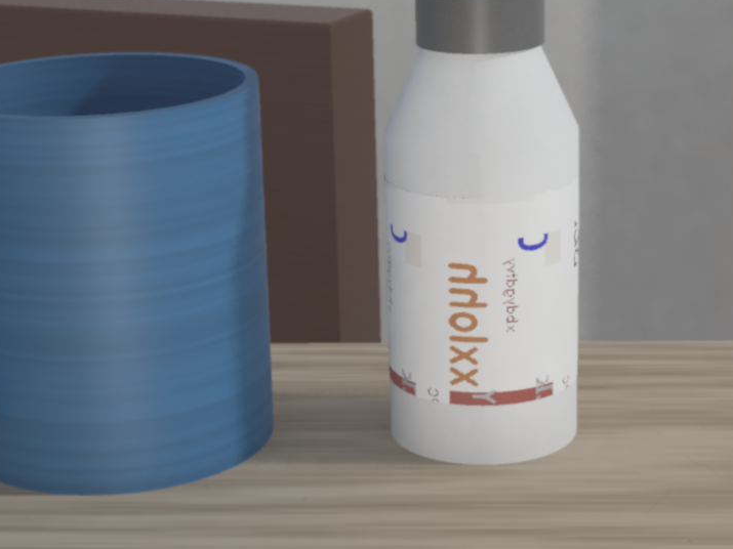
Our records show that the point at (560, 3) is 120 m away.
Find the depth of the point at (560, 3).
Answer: That 120 m doesn't fit this picture. I'd estimate 122.5in.
